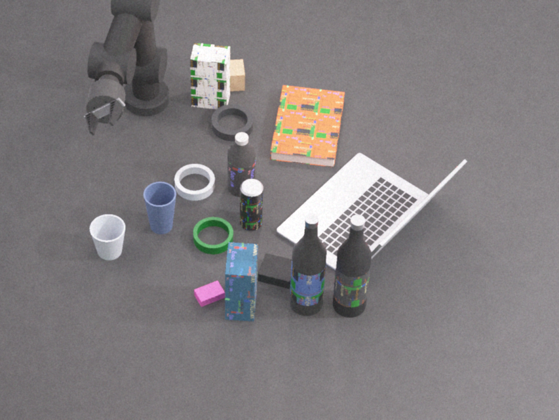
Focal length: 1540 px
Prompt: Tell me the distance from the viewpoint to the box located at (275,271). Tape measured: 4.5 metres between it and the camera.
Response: 4.5 metres

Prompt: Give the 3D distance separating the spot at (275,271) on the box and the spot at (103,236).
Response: 0.52 metres

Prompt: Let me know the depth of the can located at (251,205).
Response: 4.54 metres

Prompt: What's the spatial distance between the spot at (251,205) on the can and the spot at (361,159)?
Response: 0.46 metres

